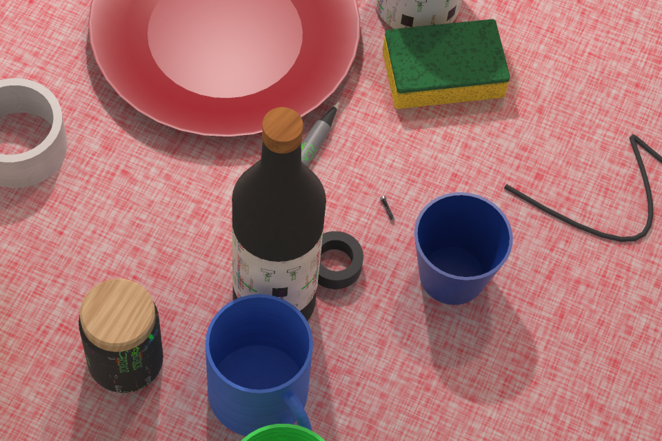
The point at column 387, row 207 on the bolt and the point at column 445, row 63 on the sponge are 159 millimetres apart.
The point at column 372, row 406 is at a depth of 1323 millimetres.
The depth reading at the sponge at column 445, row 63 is 1458 millimetres.
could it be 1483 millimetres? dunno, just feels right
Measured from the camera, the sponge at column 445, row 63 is 1458 millimetres away.
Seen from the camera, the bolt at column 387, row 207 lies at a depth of 1413 millimetres.
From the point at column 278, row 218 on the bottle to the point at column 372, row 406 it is 238 millimetres.
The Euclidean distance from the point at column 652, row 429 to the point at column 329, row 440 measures 288 millimetres.
